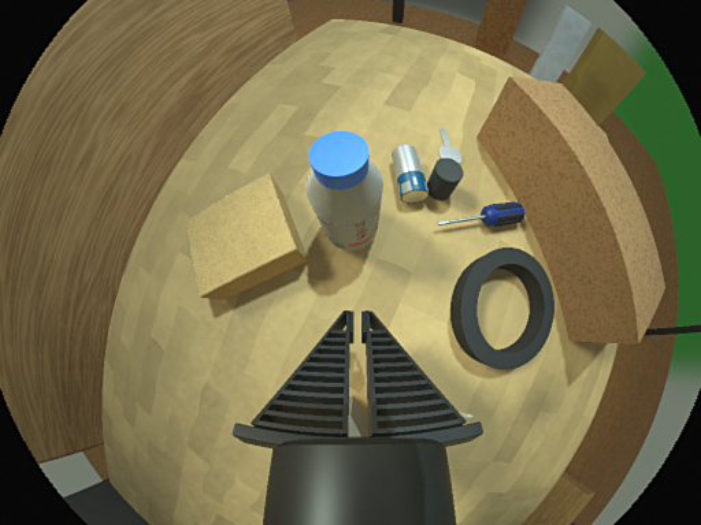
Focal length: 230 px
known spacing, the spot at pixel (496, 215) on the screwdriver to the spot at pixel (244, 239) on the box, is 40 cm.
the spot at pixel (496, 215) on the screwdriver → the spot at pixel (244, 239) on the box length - 40 cm
